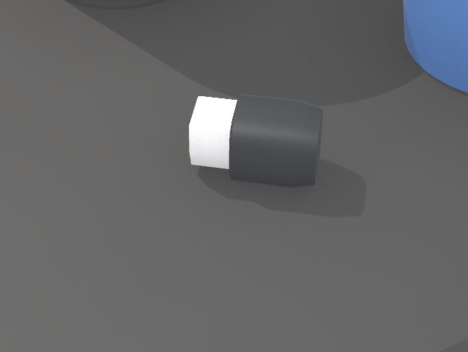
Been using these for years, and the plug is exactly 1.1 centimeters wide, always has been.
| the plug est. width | 1.1 centimeters |
